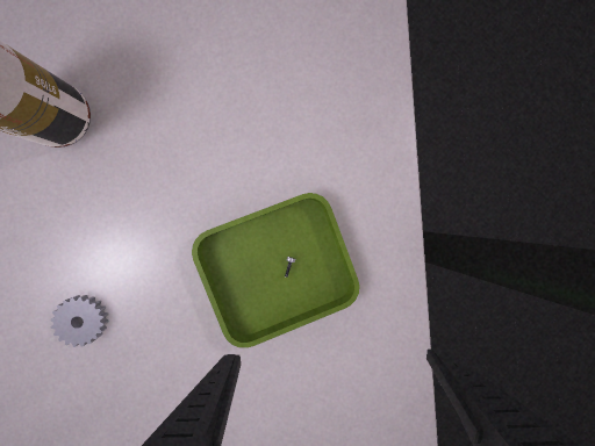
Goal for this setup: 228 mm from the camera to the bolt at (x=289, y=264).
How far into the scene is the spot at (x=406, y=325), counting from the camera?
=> 318 mm
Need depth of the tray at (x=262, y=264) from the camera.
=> 300 mm
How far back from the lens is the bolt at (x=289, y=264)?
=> 296 mm
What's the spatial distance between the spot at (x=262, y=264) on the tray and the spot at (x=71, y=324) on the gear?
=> 202 mm
